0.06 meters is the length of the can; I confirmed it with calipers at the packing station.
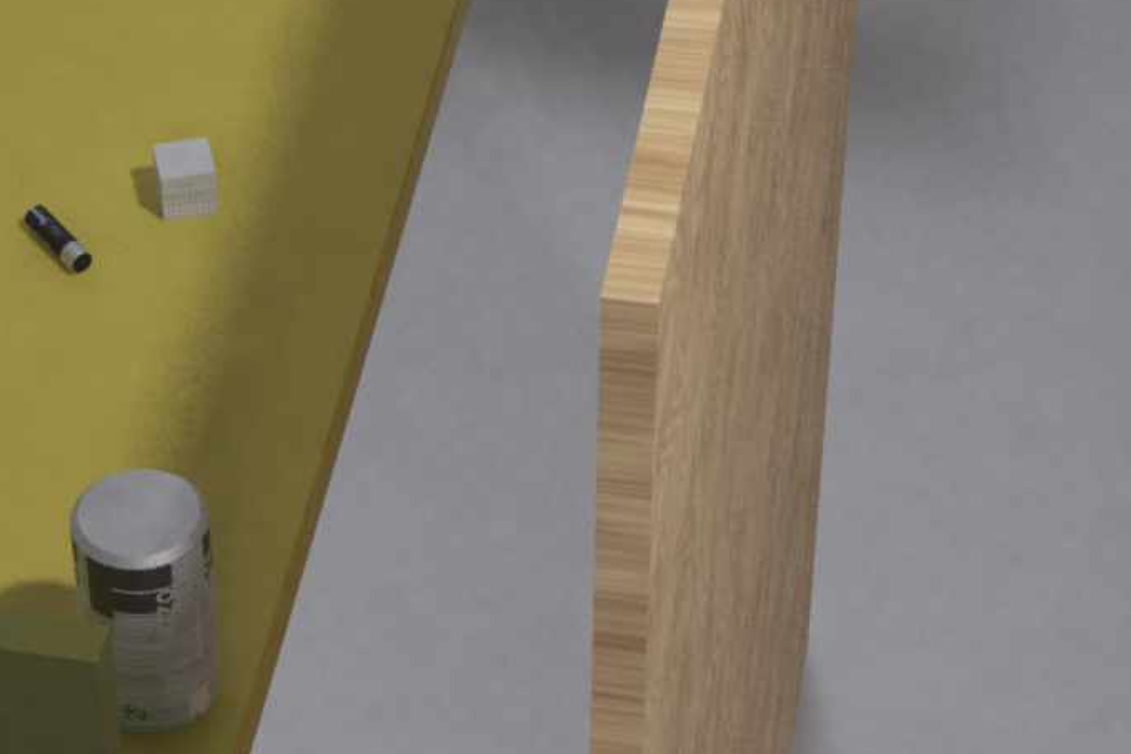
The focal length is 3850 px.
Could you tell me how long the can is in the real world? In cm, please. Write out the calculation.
Real size = 6.0 cm (your figure)
Answer: 6.0 cm
